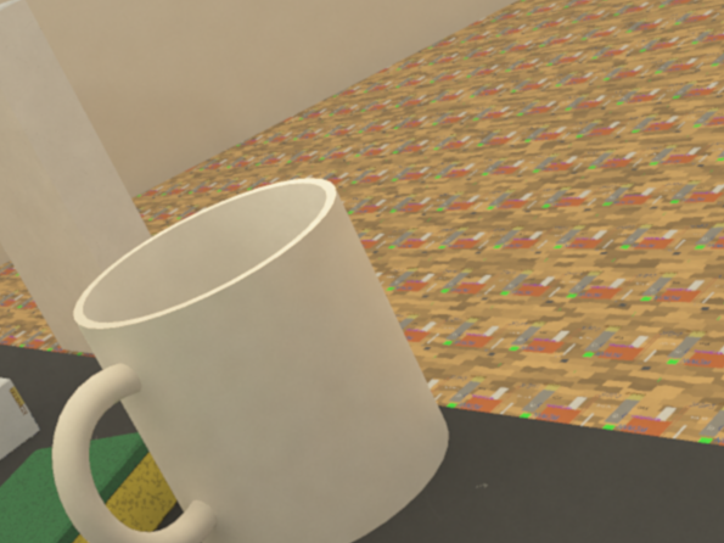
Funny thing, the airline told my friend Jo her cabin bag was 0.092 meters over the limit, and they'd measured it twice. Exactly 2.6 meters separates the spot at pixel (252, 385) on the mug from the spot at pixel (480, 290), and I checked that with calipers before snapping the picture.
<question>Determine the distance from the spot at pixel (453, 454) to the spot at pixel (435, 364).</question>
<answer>2.279 meters</answer>
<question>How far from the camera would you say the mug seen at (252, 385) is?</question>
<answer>0.507 meters</answer>
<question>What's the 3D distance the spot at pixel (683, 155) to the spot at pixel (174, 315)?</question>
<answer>2.956 meters</answer>
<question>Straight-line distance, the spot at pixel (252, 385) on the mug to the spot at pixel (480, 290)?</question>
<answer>2.6 meters</answer>
